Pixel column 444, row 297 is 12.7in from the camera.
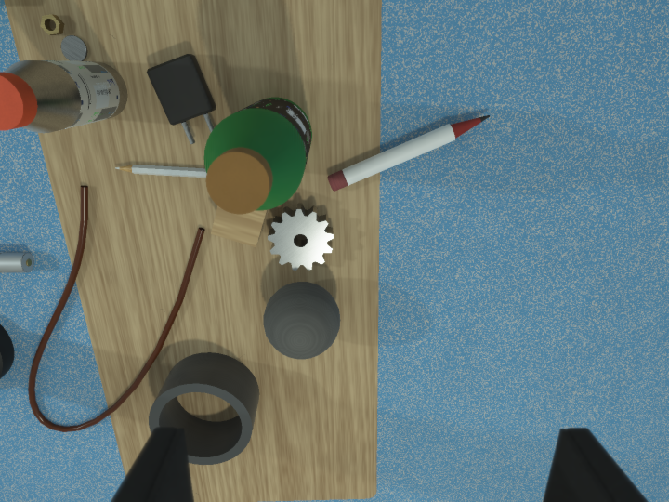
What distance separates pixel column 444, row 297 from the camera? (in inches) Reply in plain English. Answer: That's 12.7in.
